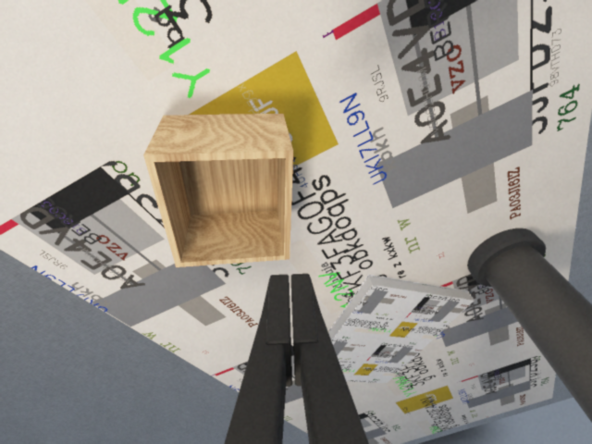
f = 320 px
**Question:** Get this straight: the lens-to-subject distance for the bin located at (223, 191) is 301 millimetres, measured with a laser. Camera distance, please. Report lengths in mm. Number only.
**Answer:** 301

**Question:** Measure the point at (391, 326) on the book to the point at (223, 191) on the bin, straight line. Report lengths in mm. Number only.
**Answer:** 316

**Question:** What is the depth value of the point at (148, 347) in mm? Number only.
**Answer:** 1961

